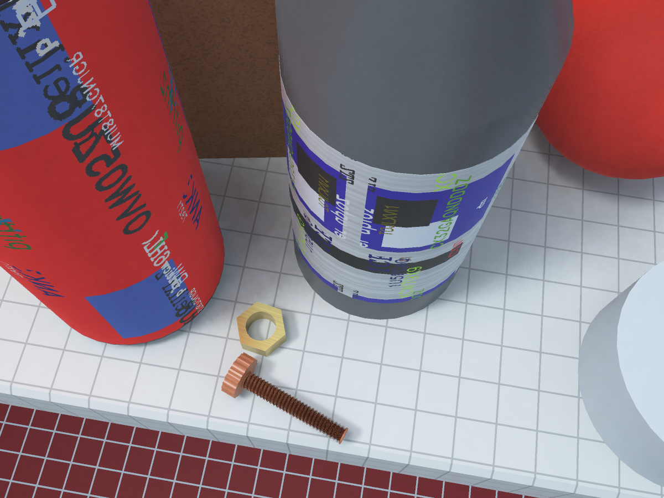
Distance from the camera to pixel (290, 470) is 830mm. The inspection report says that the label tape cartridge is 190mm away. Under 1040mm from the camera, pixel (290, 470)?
yes

